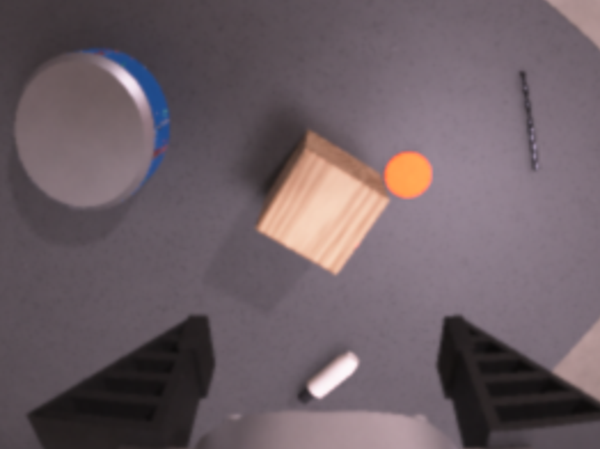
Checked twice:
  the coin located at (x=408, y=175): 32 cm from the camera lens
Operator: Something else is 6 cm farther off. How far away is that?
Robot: 38 cm.
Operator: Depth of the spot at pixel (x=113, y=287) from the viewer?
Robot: 36.6 cm.
